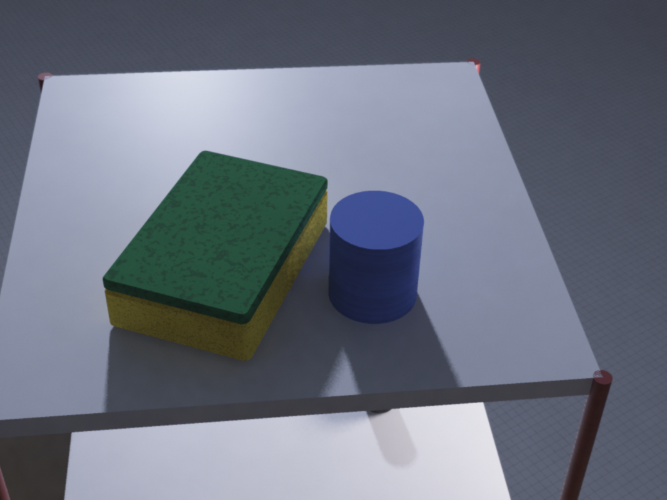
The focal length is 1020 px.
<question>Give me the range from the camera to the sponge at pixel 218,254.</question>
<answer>Its depth is about 453 mm.</answer>
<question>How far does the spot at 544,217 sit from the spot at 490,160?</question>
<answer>The distance is about 1956 mm.</answer>
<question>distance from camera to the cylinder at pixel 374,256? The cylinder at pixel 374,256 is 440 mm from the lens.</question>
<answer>Based on your figure, 440 mm.</answer>
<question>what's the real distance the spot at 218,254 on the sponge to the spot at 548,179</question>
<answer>2243 mm</answer>
